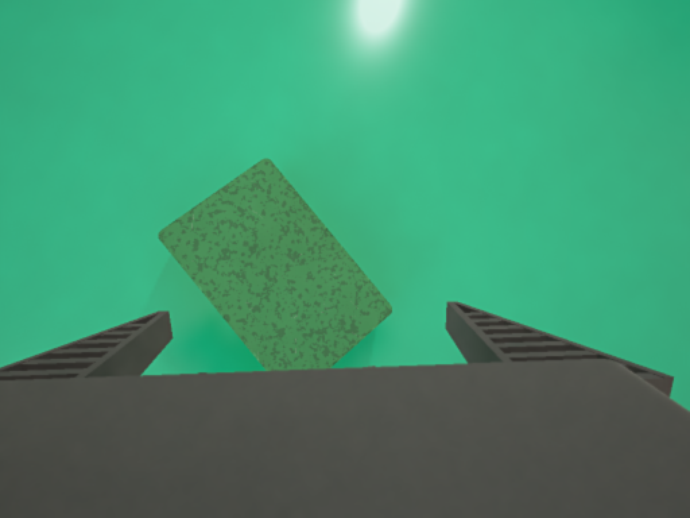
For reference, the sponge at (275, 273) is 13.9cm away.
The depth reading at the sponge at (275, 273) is 13.9cm.
